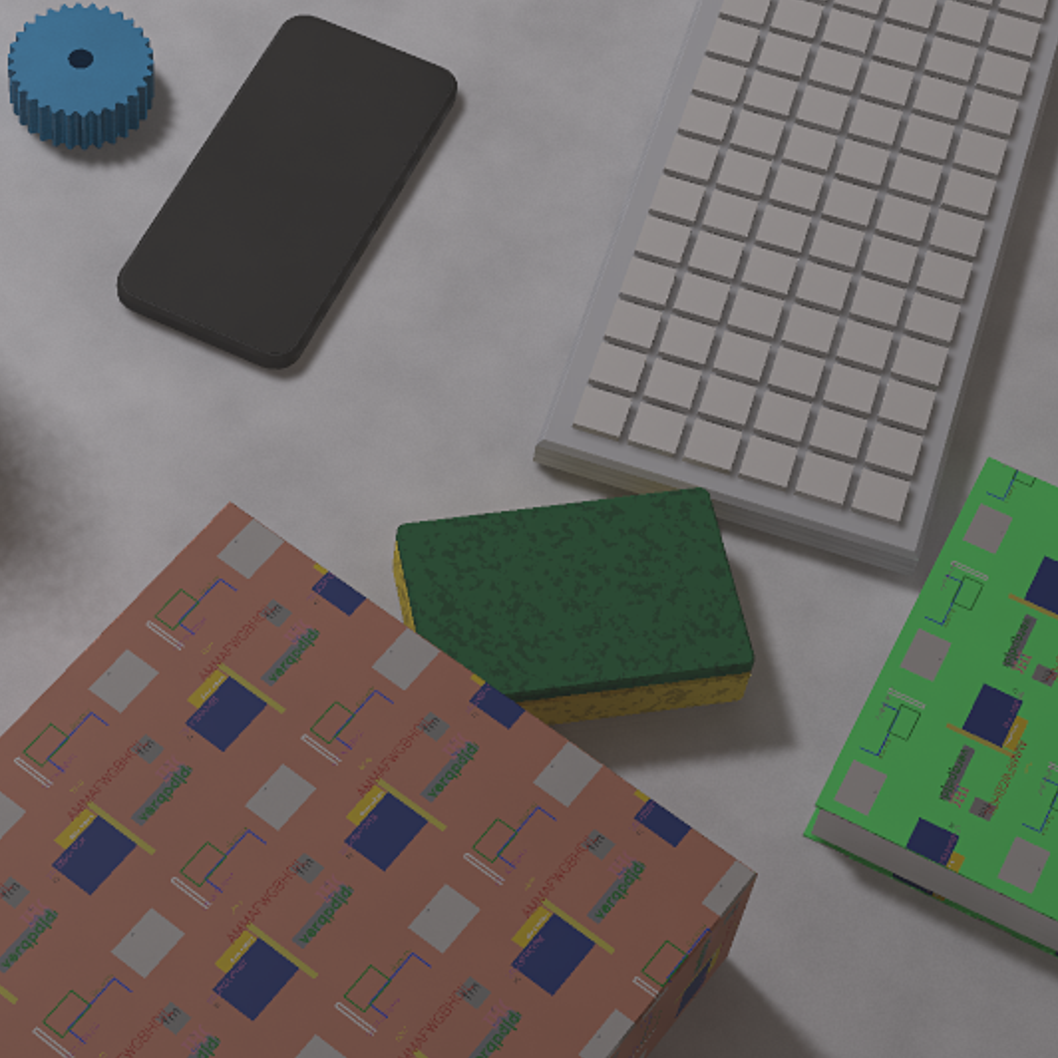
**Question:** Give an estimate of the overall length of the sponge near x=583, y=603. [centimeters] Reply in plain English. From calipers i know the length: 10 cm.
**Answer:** No need to estimate: it's 10 cm.

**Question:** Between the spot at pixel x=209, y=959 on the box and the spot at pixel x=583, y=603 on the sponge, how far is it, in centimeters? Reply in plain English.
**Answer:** I get 17.8 cm.

